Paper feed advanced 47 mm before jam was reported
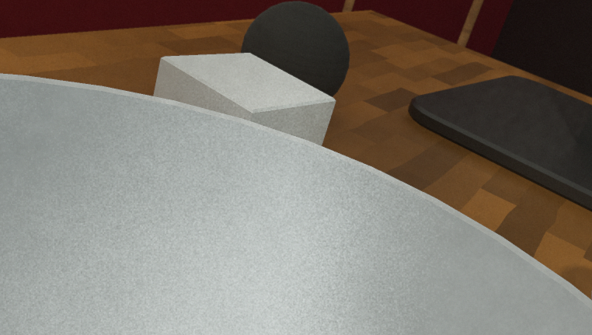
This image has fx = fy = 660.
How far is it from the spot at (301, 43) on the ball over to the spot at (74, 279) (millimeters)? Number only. 194
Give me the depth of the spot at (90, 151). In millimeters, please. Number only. 150
